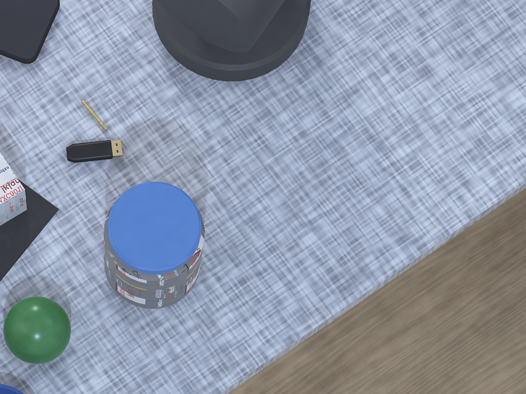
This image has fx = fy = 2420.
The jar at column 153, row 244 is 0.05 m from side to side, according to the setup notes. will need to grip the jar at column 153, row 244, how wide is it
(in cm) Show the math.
Physical span = 5.0 cm (given)
No estimate is needed, so the answer is 5.0 cm.
